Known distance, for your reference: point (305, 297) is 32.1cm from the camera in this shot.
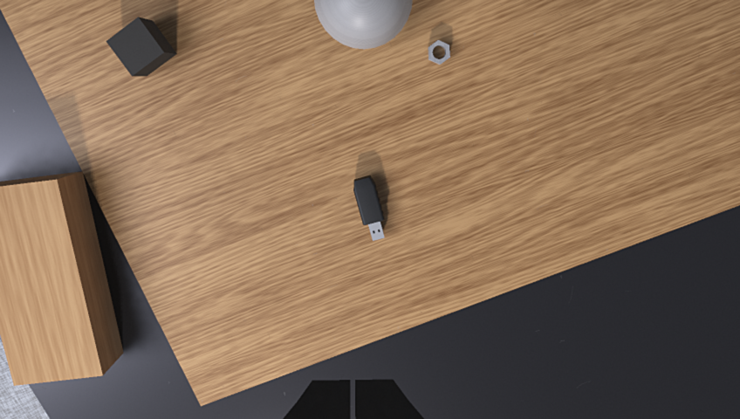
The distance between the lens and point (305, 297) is 32.1cm.
